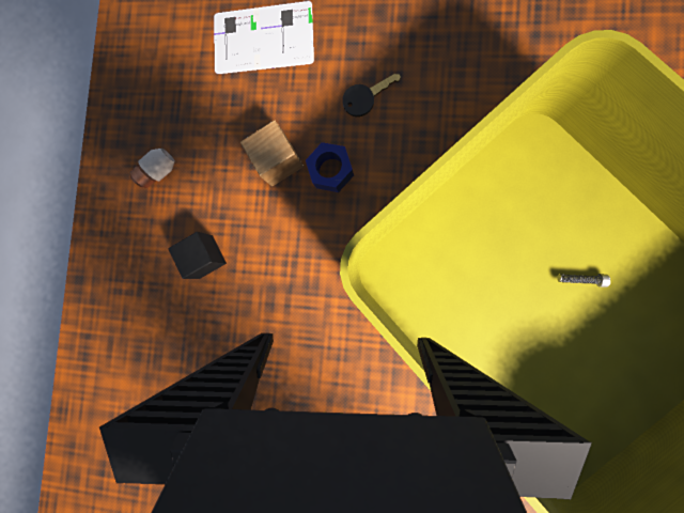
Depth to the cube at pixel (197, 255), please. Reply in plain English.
The camera is 27 cm from the cube at pixel (197, 255).
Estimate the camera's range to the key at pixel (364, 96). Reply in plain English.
Somewhere near 29 cm.
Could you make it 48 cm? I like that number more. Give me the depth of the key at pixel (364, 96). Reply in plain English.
Approximately 29 cm.
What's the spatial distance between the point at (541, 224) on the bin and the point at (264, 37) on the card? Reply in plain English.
approx 27 cm
